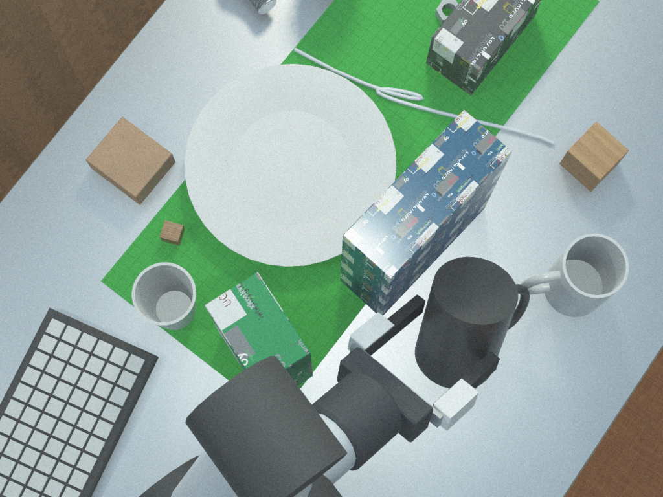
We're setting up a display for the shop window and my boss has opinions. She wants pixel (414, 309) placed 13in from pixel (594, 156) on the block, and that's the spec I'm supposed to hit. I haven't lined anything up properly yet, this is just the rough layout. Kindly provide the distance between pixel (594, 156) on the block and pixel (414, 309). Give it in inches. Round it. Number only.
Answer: 11
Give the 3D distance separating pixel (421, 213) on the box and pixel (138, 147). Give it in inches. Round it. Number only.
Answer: 14
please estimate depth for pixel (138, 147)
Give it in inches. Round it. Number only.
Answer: 51
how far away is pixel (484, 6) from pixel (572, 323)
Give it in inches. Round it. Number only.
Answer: 14
